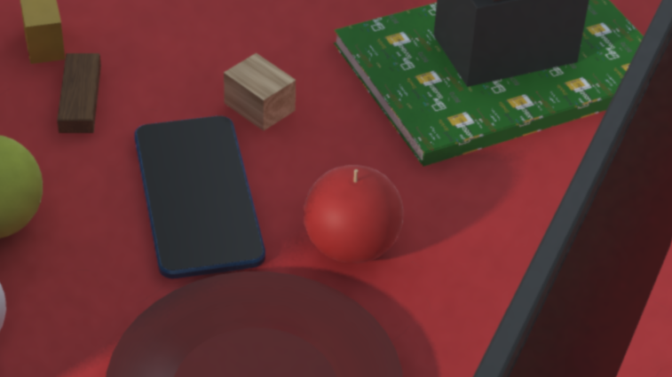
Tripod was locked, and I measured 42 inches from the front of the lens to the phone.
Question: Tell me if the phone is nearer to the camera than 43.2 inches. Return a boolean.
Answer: True

